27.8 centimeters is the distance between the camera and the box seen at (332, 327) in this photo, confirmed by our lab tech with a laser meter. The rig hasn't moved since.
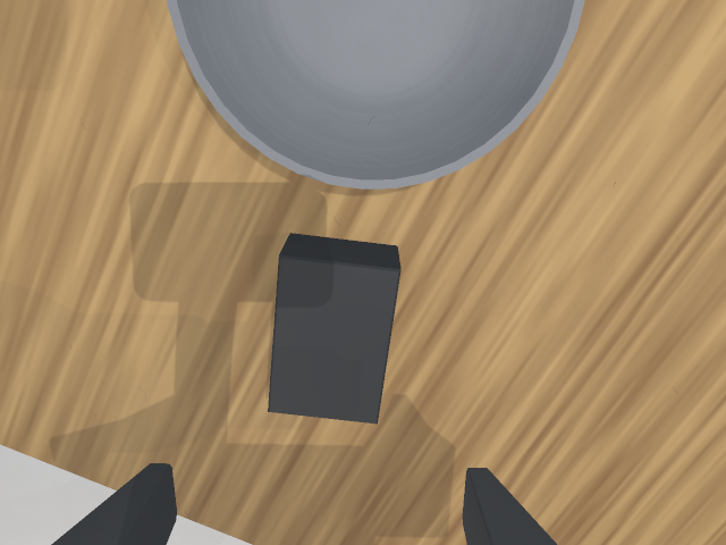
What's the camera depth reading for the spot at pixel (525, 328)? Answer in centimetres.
32.2
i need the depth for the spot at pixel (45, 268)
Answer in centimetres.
31.4
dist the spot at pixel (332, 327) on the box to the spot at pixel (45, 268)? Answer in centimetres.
17.2
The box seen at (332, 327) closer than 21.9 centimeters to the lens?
no
